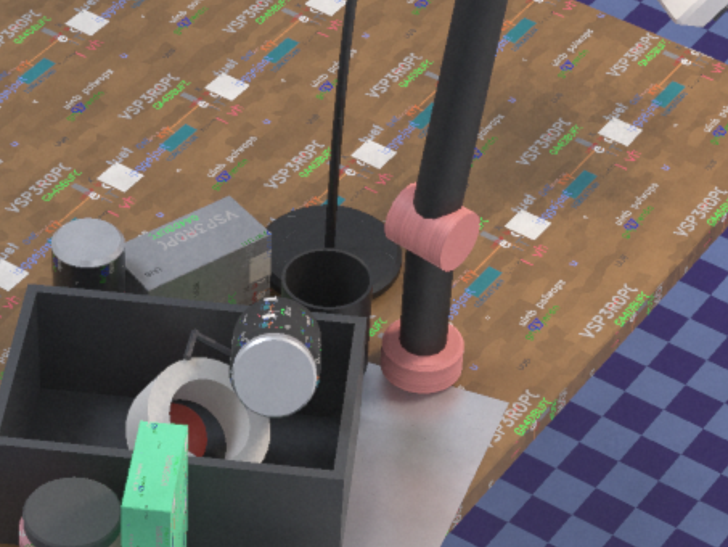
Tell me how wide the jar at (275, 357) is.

7 centimeters.

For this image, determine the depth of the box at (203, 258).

269 centimeters.

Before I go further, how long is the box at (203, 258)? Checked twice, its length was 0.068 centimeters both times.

That 0.068 centimeters doesn't fit this picture. I'd estimate 13 centimeters.

